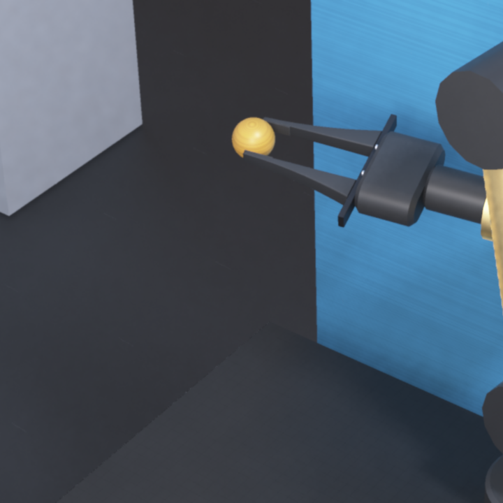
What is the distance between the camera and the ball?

Approximately 1.81 metres

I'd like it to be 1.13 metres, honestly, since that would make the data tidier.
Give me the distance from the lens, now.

Approximately 1.81 metres

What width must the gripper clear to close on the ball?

Approximately 0.04 metres

